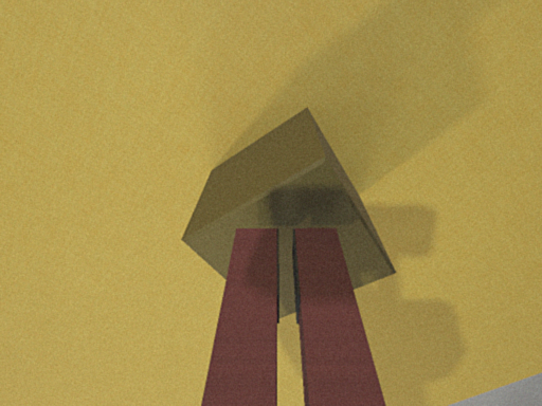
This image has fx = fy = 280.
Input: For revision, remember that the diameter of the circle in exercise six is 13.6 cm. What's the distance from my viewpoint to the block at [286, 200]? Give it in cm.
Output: 9.3
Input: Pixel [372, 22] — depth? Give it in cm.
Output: 11.7
